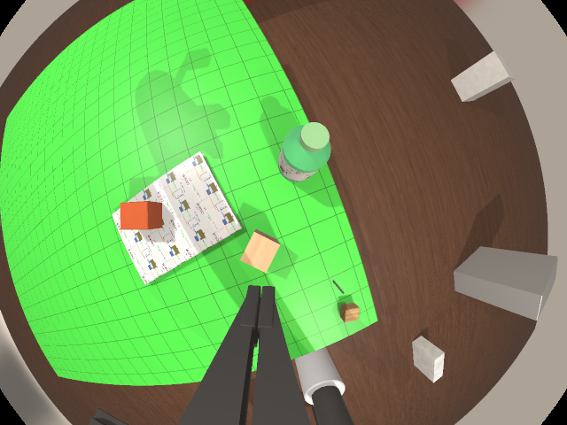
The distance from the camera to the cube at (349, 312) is 0.312 meters.
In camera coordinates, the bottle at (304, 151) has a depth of 0.218 meters.
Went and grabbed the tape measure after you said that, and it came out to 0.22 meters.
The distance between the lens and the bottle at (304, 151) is 0.22 meters.
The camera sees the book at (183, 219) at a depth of 0.303 meters.
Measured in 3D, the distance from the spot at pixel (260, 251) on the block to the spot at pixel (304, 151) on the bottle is 0.139 meters.
